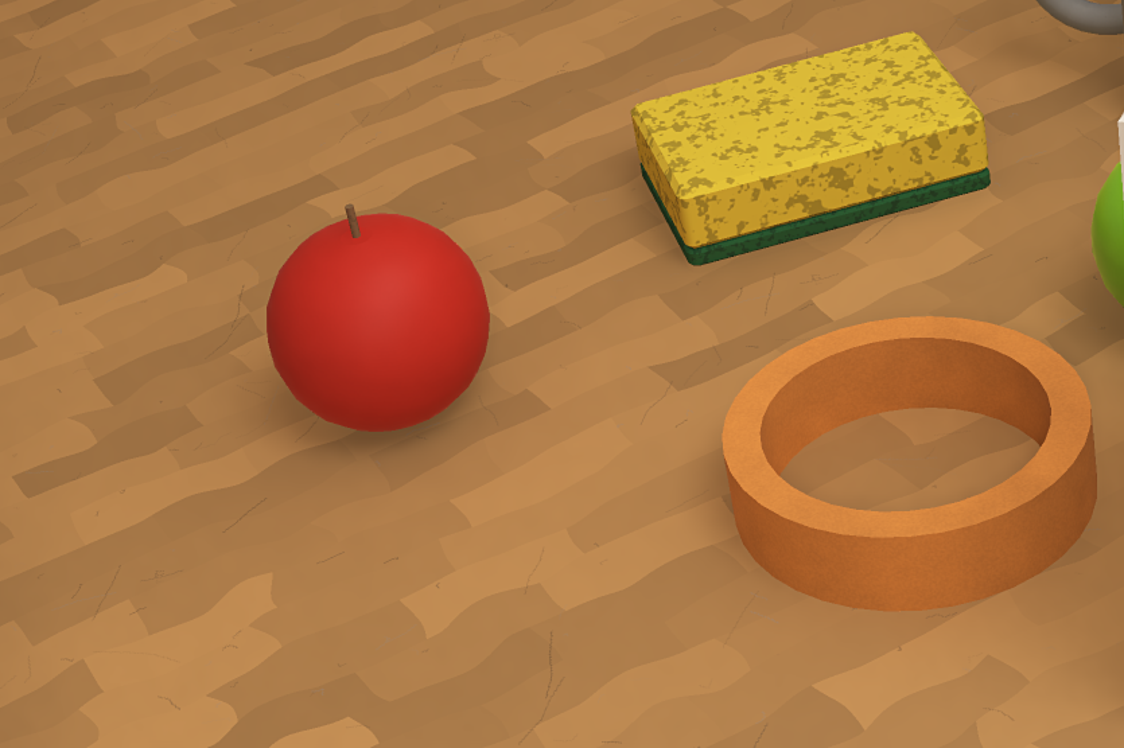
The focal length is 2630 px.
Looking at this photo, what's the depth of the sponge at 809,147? Approximately 814 millimetres.
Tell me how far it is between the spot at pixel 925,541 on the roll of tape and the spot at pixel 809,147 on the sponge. Around 191 millimetres.
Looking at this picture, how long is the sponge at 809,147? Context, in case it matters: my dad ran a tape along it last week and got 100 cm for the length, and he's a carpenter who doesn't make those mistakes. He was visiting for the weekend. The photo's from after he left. About 104 millimetres, going by the photo. Is 100 cm a typo?
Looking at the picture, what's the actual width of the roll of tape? It's about 93 millimetres across.
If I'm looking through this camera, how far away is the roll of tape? Around 653 millimetres.
